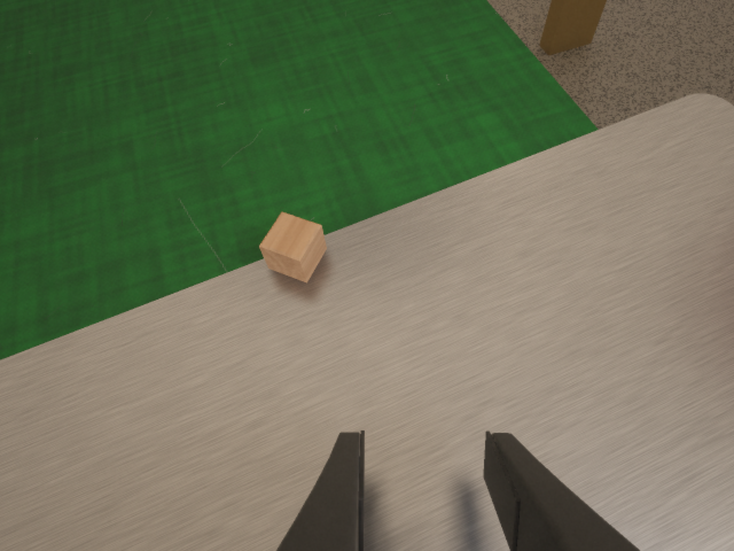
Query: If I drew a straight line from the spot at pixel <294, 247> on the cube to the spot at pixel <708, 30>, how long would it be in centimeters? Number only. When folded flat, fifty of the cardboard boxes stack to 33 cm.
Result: 192.9
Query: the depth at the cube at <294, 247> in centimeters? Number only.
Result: 20
